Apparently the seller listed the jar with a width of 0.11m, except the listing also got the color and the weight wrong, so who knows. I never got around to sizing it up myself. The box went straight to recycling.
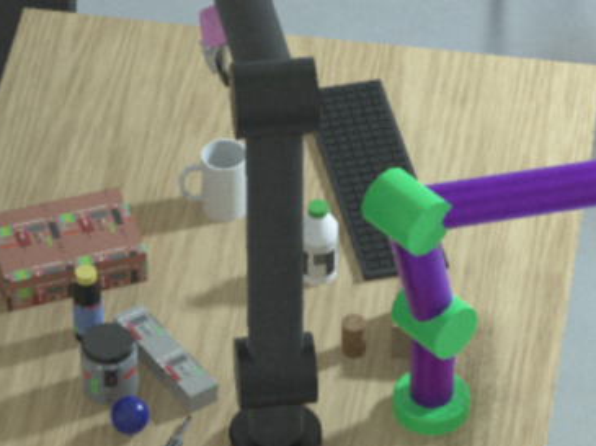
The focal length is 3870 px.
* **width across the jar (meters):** 0.08
